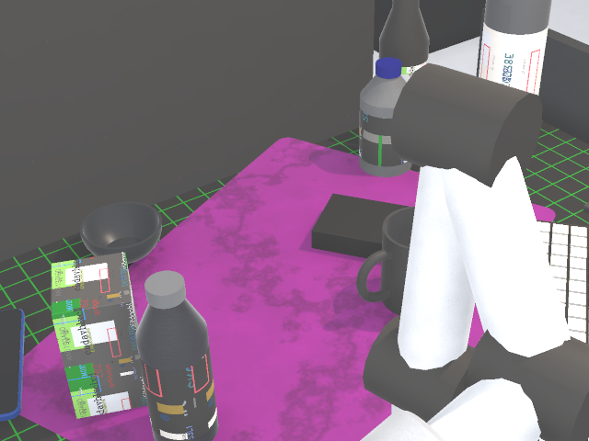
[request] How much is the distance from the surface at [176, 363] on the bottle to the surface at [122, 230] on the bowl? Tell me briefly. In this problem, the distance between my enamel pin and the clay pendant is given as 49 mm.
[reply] Around 338 mm, point to point.
